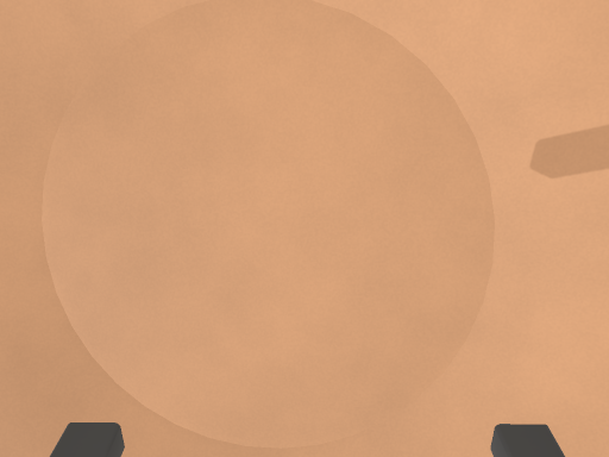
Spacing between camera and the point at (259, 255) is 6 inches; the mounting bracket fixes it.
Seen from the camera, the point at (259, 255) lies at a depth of 6 inches.
